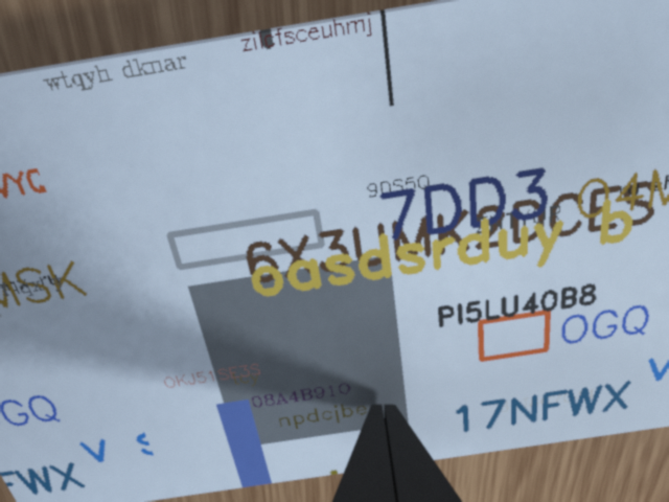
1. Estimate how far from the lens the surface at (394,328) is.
~11.6 cm
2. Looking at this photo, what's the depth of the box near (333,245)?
~10.7 cm
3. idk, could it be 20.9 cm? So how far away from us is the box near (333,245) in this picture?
~10.7 cm
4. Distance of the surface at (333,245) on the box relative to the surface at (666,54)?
~9.2 cm
